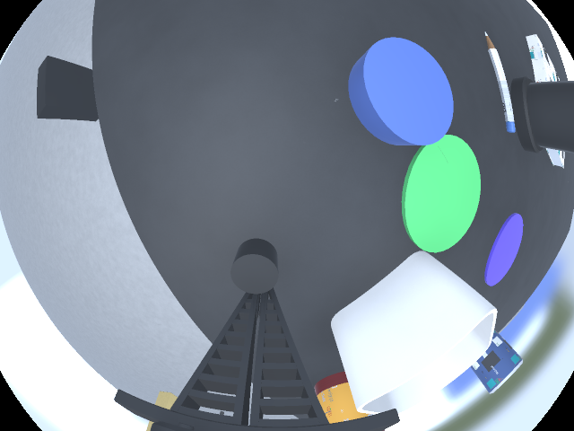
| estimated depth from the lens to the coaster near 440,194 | 11 centimetres |
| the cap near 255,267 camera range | 9.8 centimetres |
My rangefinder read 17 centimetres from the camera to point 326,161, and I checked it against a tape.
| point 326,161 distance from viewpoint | 17 centimetres |
